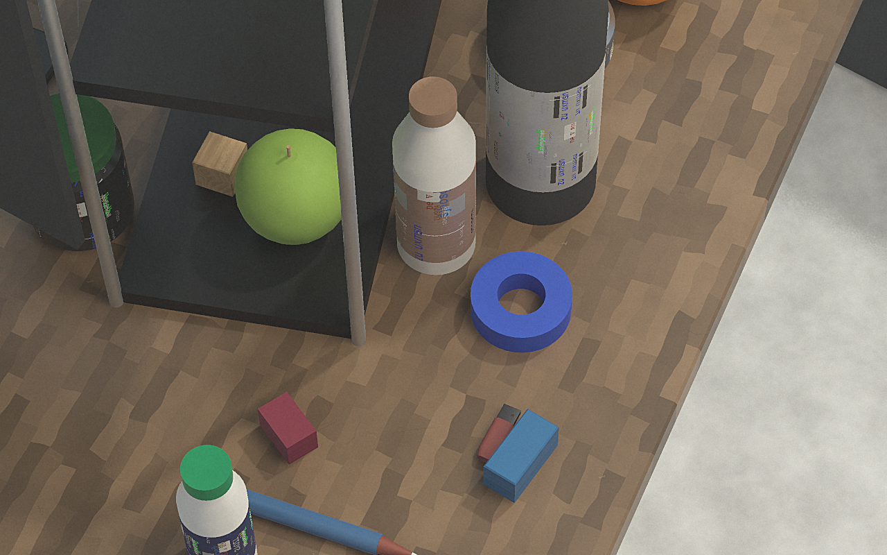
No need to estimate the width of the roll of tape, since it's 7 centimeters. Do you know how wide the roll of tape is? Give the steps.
Real size ≈ 7.0 cm (your figure)
No estimate is needed, so the answer is 7.0 cm.
